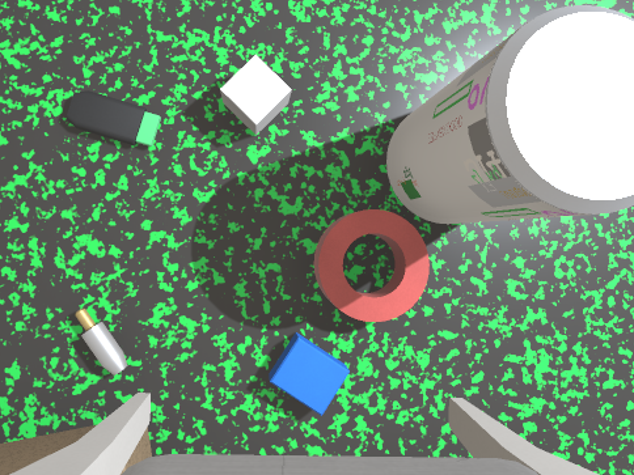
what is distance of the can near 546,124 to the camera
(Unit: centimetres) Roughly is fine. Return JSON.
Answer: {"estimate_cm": 15}
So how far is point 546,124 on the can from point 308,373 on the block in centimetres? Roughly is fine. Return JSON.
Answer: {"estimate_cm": 16}
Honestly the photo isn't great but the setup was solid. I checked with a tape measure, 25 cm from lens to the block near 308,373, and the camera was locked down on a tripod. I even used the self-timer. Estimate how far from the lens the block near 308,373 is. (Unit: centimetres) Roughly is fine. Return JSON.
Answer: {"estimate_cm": 25}
